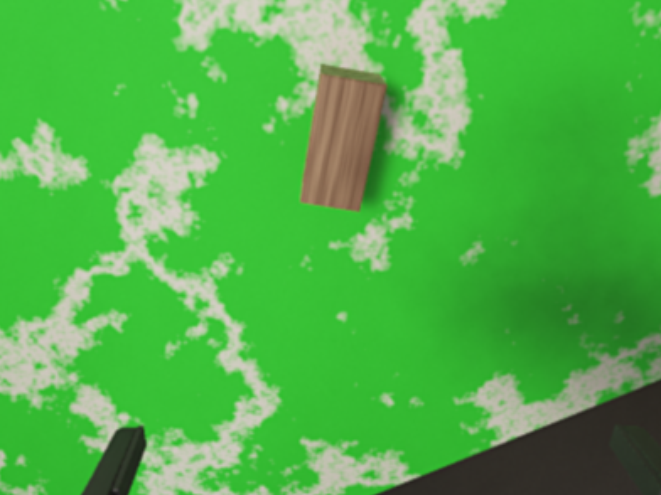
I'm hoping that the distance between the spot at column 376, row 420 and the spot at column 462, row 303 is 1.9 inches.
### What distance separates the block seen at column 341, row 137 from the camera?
Roughly 13.5 inches

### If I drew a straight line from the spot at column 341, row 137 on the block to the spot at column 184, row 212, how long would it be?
Roughly 5.6 inches

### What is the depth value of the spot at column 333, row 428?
Roughly 19.9 inches

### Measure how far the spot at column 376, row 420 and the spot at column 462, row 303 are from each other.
Roughly 5.4 inches

